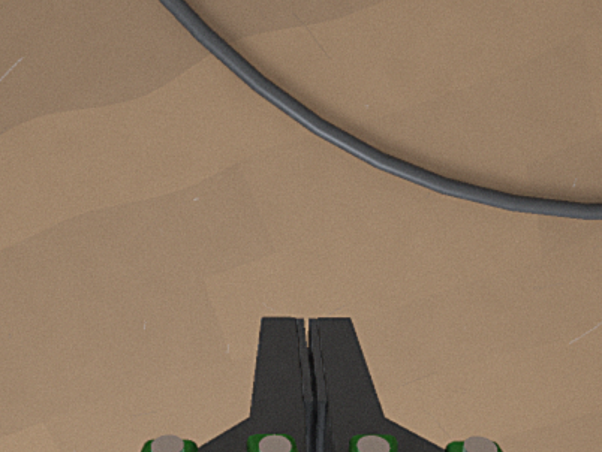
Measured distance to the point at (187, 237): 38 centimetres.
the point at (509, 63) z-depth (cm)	36
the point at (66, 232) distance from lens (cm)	37
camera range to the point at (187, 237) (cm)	38
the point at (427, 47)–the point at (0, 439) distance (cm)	32
